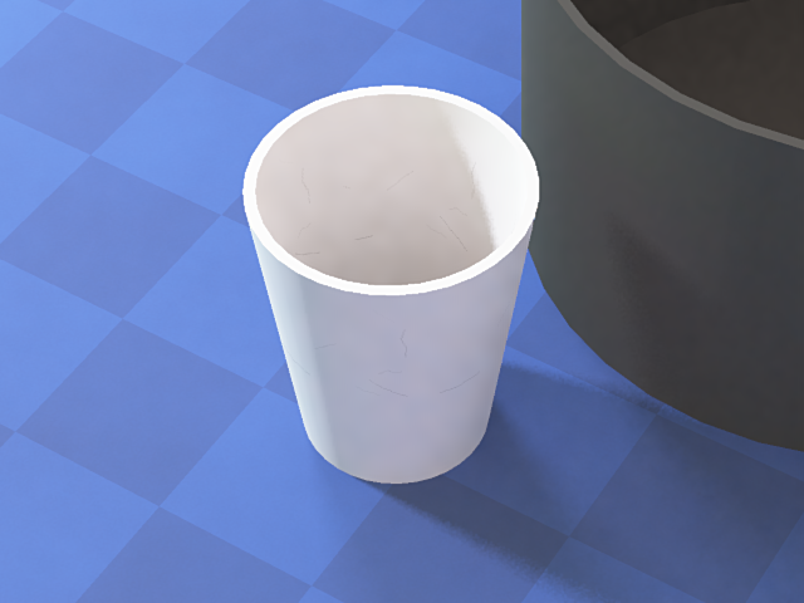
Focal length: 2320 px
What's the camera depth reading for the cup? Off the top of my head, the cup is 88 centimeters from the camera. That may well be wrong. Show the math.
Physical size ≈ 6.9 cm
Edges: (274, 316), (527, 246)
Apparent size = √((527 - 274)² + (316 - 246)²) = 263 px
Depth = focal length · physical size / apparent size = 2320 · 6.9 / 263 = 60.9 cm
